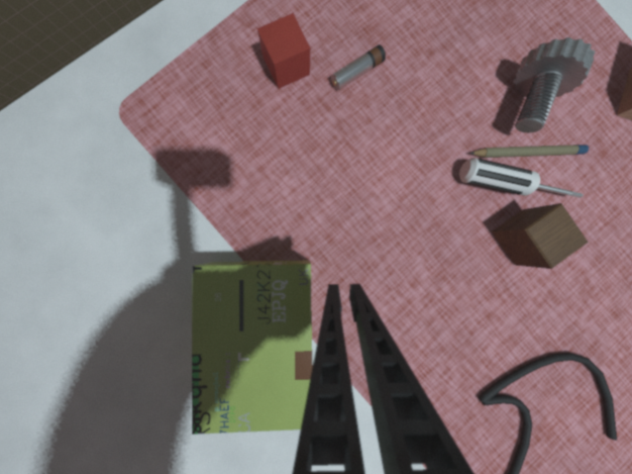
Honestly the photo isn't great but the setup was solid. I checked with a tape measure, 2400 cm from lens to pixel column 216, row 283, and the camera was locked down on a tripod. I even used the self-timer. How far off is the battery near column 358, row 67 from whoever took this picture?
About 21.8 cm.
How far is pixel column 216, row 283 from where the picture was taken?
That 2400 cm doesn't fit this picture. I'd estimate 18.1 cm.
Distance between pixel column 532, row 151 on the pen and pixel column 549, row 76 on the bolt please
Roughly 5.8 cm.
